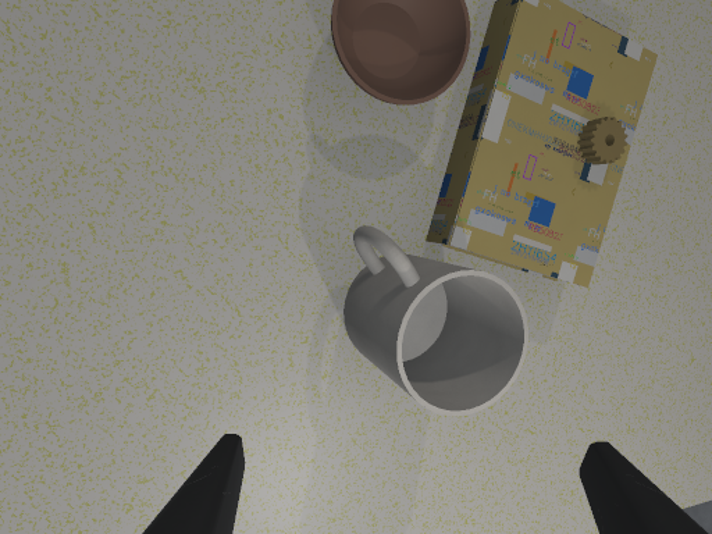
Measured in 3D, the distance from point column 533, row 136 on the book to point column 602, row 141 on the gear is 1.9 inches.
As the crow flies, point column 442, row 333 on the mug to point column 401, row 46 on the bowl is 8 inches.
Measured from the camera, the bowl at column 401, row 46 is 13.6 inches away.
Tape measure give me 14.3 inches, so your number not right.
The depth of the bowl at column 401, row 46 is 14.3 inches.
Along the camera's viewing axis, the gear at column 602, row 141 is 14.6 inches out.
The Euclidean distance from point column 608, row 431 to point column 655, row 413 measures 2.3 inches.
